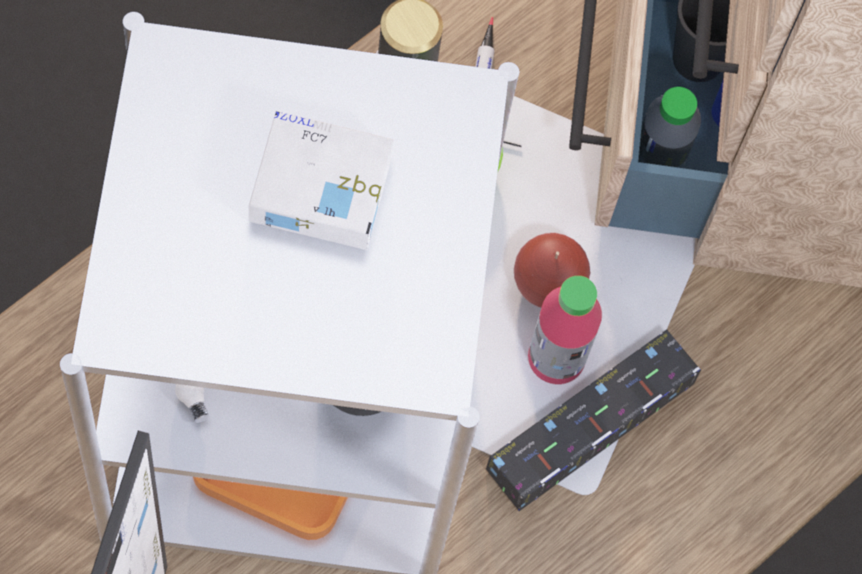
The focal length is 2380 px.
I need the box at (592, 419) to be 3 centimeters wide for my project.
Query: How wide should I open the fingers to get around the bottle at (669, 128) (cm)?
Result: 5 centimeters
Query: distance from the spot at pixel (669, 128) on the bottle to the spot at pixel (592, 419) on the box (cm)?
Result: 26 centimeters
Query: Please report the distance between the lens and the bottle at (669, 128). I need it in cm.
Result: 204 centimeters
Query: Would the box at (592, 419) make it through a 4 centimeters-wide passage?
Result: no
